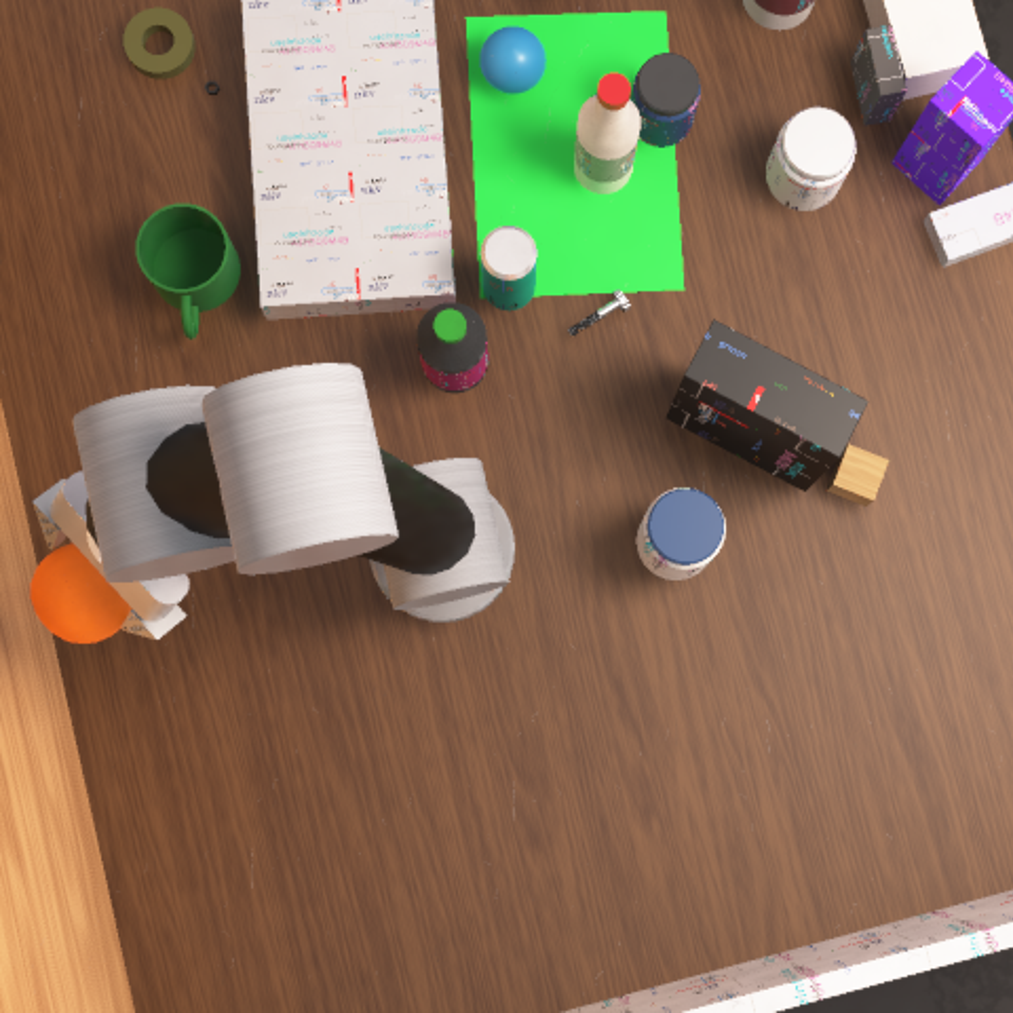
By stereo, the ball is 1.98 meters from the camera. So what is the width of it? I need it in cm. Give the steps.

Distance from the camera = 198.0 cm, as given
Edge pixels: (489, 36), (536, 84)
Size in pixels = sqrt((536 - 489)**2 + (84 - 36)**2) = 67 px
Focal length ~ 1990 px
Actual size = distance from the camera * size in pixels / focal length = 198.0 * 67 / 1990 = 6.7 cm
